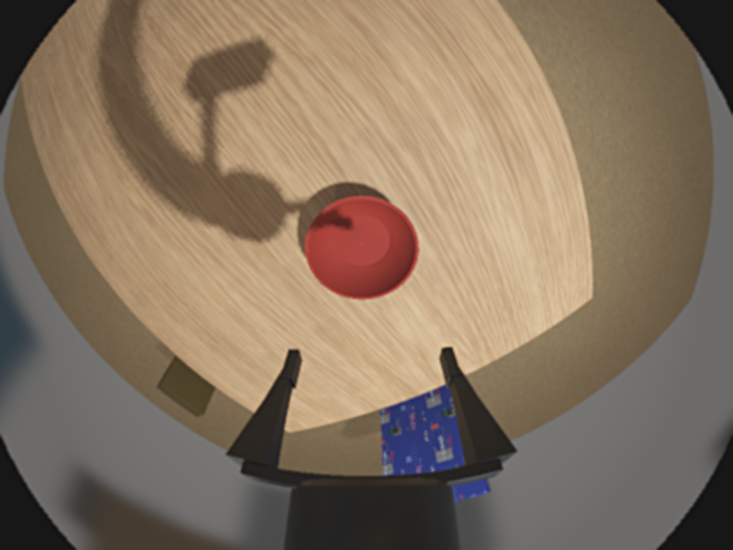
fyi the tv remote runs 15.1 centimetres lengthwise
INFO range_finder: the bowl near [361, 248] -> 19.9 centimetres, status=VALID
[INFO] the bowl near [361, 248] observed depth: 19.9 centimetres
